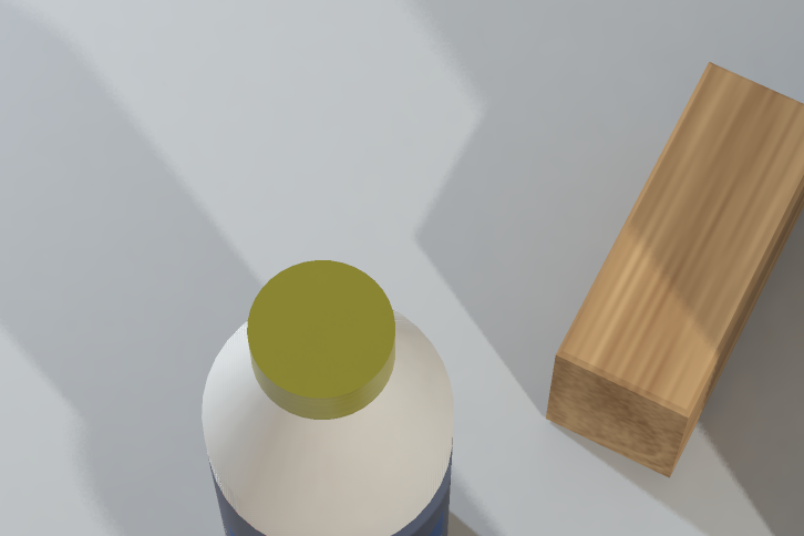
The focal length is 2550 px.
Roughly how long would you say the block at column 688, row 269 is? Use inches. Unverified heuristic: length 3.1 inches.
Maybe 4 inches.
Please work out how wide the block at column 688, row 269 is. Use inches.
1.5 inches, roughly.
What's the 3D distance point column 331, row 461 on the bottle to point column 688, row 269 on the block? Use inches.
Roughly 5.6 inches in a straight line.
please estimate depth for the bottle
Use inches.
About 21 inches from the camera.
